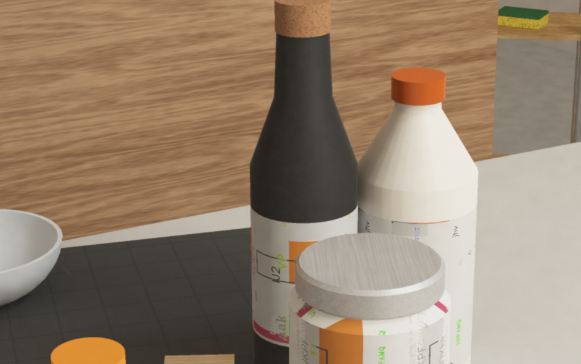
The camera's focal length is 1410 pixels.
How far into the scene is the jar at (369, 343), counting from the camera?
approximately 639 millimeters

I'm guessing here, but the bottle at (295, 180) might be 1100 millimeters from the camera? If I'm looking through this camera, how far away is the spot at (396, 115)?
approximately 784 millimeters

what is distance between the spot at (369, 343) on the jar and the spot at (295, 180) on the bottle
approximately 142 millimeters

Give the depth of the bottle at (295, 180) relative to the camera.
approximately 755 millimeters

